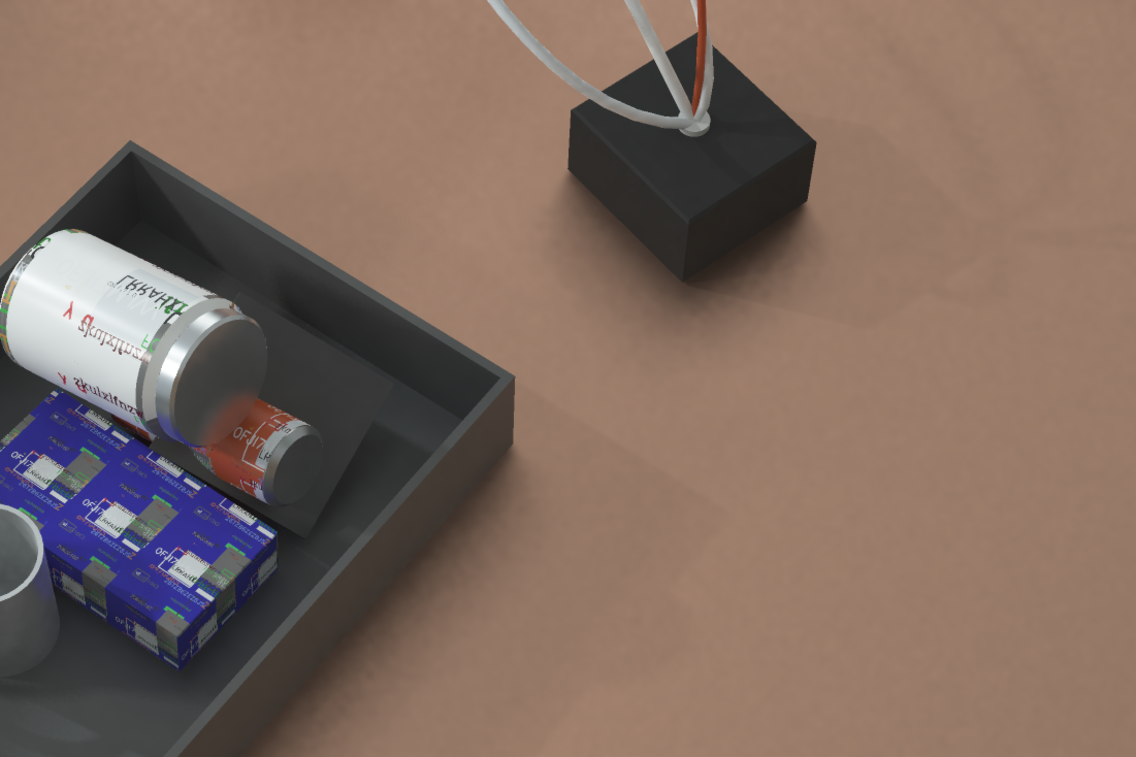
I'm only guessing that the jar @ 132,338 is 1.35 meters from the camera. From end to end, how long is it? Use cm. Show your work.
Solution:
Distance: about 175.7 cm
Opposite edges: (9, 277), (255, 399)
Apparent size = sqrt((255 - 9)^2 + (399 - 277)^2) = 275 px
Focal length: about 3000 px
Physical size = distance * apparent size / focal length = 175.7 * 275 / 3000 = 16.1 cm
